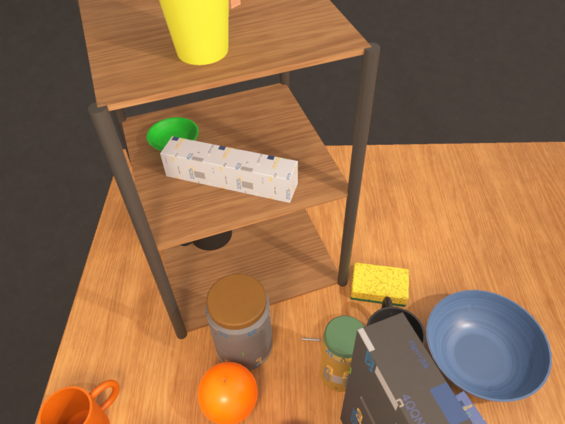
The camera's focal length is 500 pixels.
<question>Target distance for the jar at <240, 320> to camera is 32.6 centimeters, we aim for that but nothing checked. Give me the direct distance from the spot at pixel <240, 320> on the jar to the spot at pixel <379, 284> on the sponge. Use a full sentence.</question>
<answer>In the real scene, the spot at pixel <240, 320> on the jar and the spot at pixel <379, 284> on the sponge are separated by 27.5 centimeters, point to point.</answer>
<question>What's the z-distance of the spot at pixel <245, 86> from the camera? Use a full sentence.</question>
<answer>The range from the camera to the spot at pixel <245, 86> is 231.5 centimeters.</answer>
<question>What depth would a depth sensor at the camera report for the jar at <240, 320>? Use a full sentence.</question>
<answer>The distance from the camera to the jar at <240, 320> is 65.1 centimeters.</answer>
